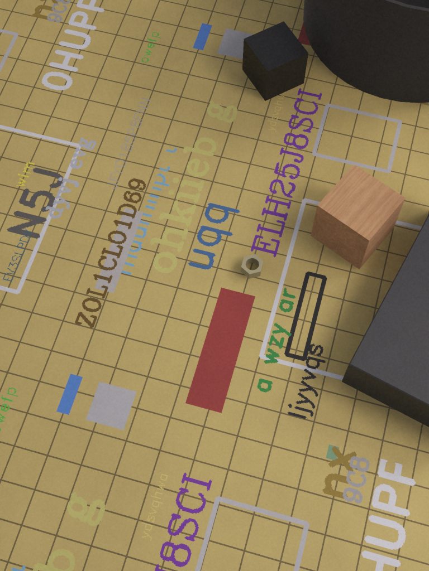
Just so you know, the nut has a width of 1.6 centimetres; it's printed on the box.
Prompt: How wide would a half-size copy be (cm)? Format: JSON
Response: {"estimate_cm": 0.8}

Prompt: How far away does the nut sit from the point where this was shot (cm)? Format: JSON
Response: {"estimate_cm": 69.2}

